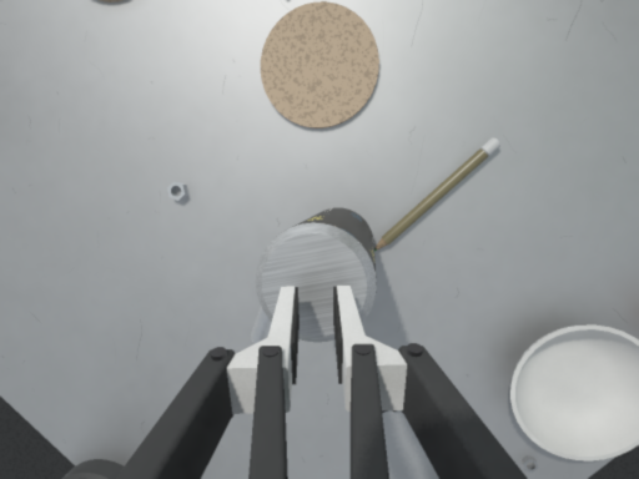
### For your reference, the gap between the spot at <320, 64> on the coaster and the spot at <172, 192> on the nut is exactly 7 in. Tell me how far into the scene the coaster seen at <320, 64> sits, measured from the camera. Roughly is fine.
13 in.

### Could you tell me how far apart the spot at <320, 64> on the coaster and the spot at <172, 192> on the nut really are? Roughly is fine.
7 in.

